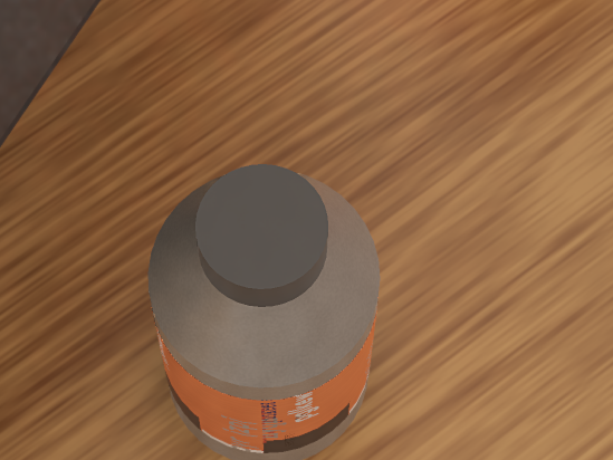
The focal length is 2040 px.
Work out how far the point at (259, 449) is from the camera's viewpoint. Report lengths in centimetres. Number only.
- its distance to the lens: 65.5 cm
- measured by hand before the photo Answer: 65.5
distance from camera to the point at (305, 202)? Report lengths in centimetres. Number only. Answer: 56
